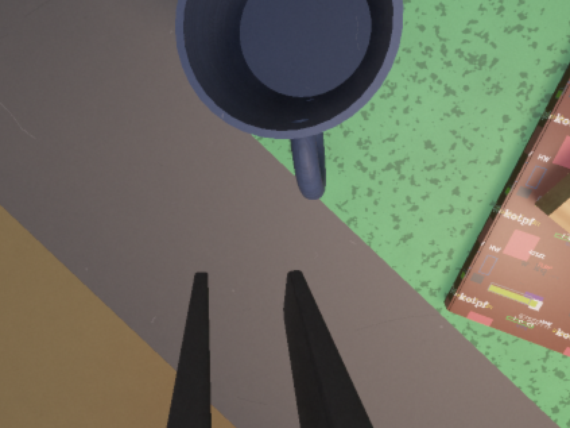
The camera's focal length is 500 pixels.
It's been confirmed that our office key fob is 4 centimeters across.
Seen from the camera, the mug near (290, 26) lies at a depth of 26.7 centimeters.
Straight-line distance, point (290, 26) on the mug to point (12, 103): 18.6 centimeters.
